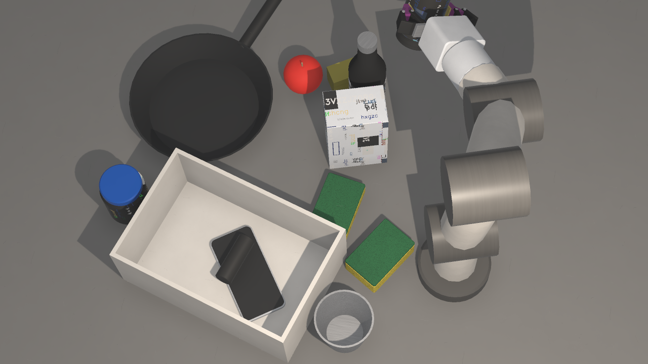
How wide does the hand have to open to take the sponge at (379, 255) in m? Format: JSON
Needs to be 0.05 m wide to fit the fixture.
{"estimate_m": 0.07}
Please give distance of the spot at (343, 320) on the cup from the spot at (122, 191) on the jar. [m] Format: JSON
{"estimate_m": 0.4}
